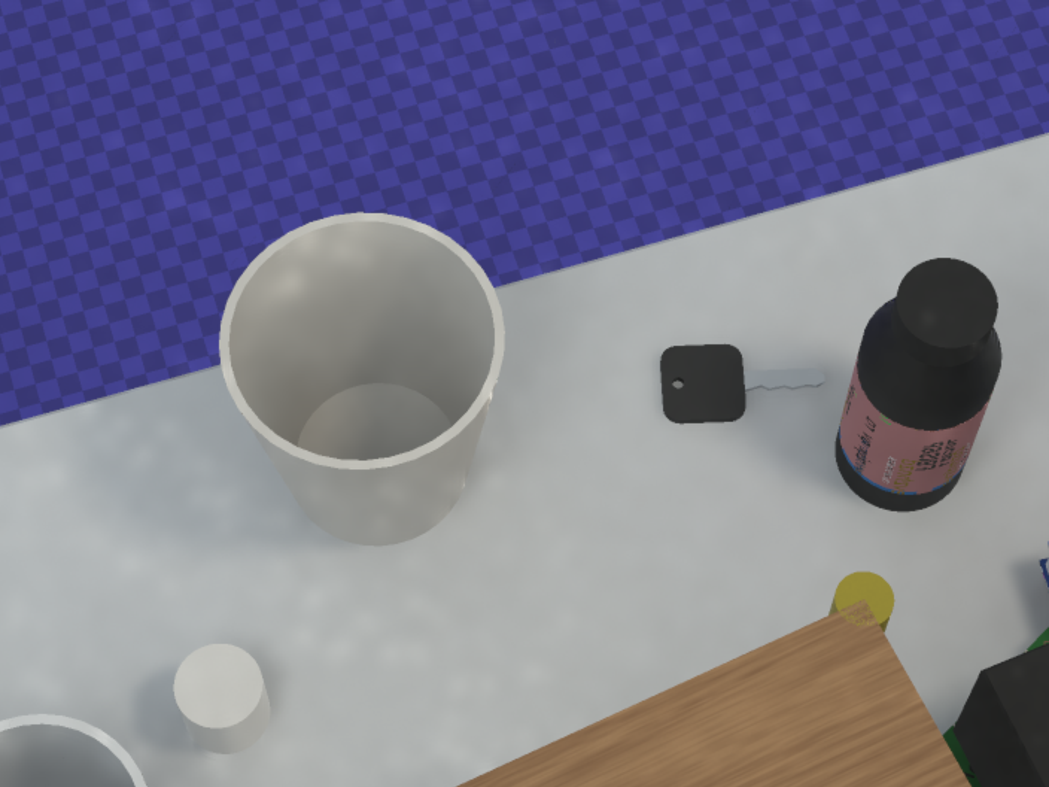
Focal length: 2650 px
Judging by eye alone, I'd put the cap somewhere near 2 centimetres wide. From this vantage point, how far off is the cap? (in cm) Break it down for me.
Physical span ~ 2.7 cm
Edge pixels: (180, 712), (263, 685)
Apparent span = sqrt((263 - 180)**2 + (712 - 685)**2) = 87 px
Distance = focal length * physical span / apparent span = 2650 * 2.7 / 87 = 82.2 cm
